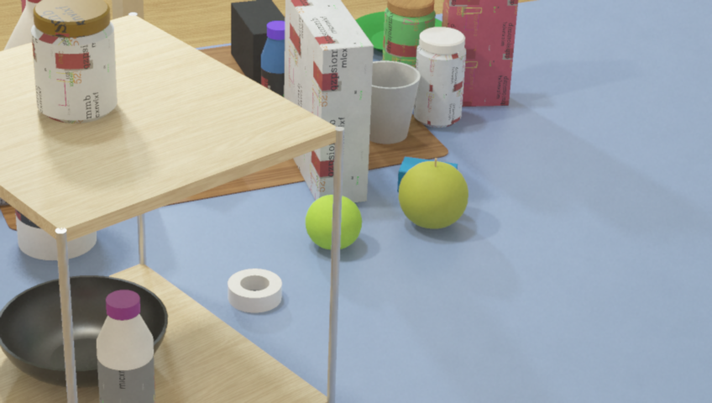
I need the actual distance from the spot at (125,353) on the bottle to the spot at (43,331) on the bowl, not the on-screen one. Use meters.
0.22
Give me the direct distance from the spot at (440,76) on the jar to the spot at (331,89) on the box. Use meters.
0.26
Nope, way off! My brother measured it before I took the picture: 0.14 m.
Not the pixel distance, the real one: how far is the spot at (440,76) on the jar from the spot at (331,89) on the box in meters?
0.14
